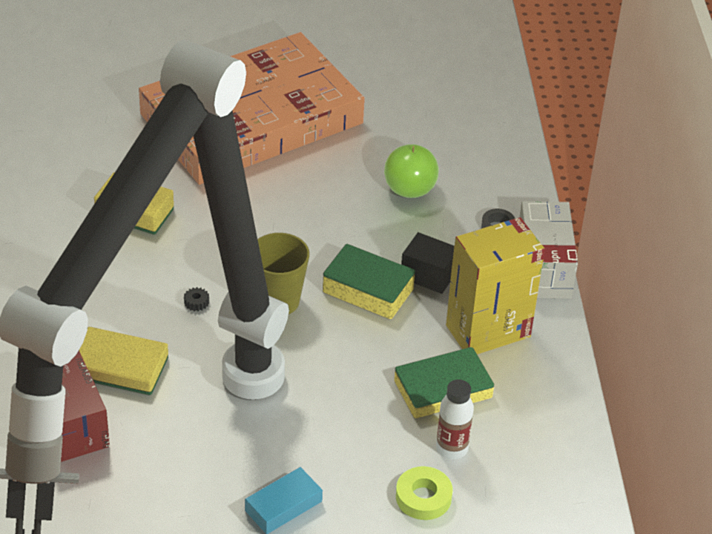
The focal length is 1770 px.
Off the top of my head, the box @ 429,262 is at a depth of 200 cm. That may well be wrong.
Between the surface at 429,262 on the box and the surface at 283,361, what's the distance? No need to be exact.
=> ~27 cm
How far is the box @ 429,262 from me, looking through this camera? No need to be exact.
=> ~247 cm
